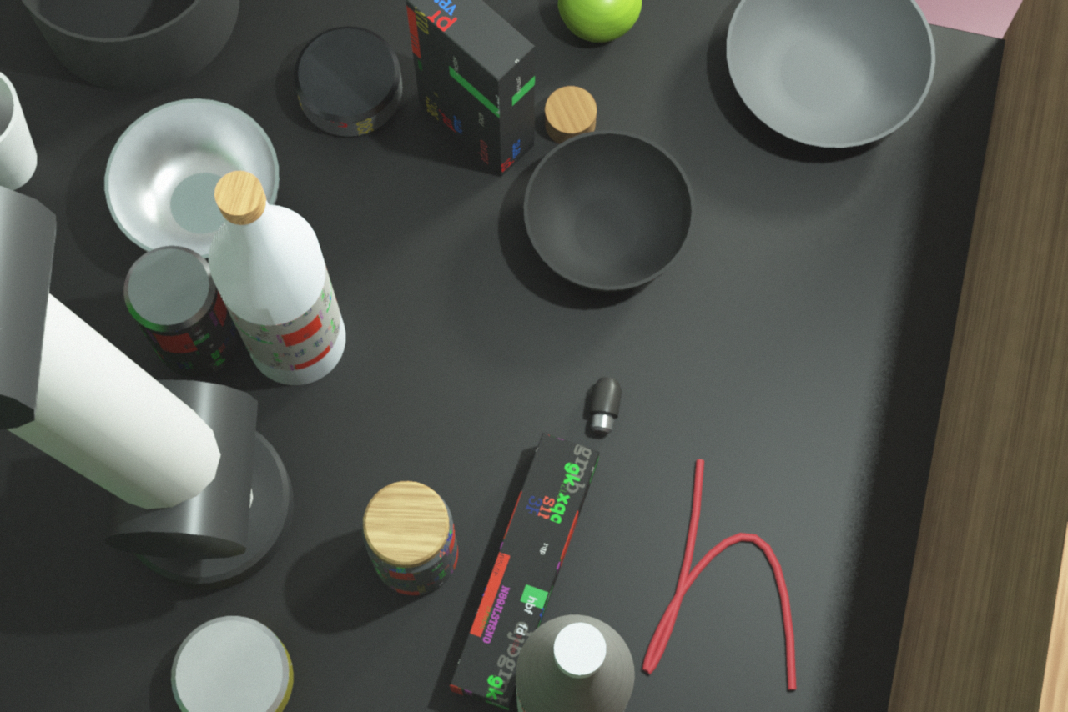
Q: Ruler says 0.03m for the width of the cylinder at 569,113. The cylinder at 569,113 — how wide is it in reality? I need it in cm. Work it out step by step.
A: Actual size = 3.0 cm (your figure)
No estimate is needed, so the answer is 3.0 cm.
